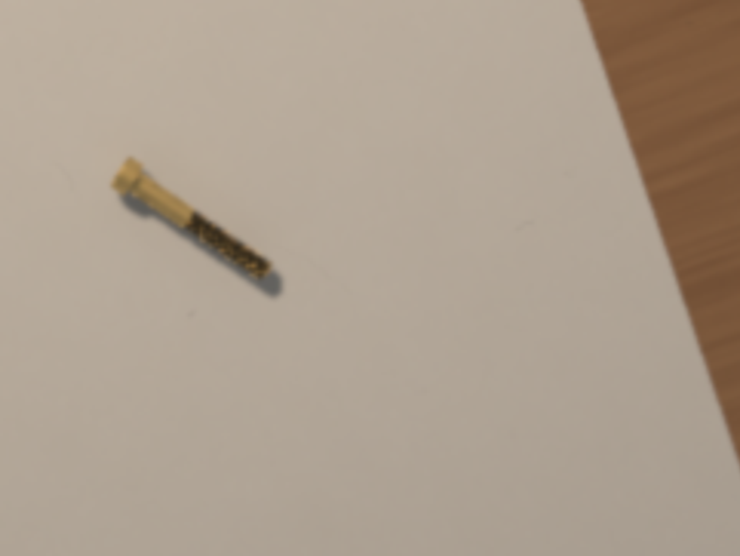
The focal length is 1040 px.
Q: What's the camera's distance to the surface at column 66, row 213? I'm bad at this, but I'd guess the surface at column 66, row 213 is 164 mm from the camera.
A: Somewhere near 218 mm.
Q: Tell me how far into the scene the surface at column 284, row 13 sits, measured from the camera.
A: That's 215 mm.
